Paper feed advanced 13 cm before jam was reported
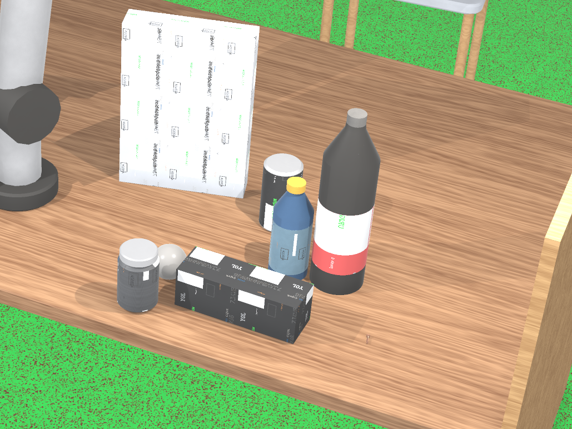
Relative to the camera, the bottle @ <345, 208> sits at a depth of 217 cm.
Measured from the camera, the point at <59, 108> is 233 cm away.
